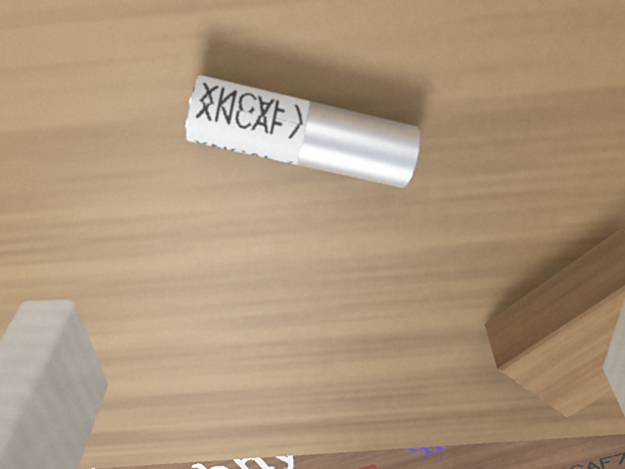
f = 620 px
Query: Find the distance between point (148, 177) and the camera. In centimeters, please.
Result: 15.5
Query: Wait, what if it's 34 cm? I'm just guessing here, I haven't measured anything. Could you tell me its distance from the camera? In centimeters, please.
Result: 15.5
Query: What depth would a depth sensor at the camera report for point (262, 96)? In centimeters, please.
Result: 13.3
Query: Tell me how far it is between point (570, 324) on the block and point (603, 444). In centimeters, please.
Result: 9
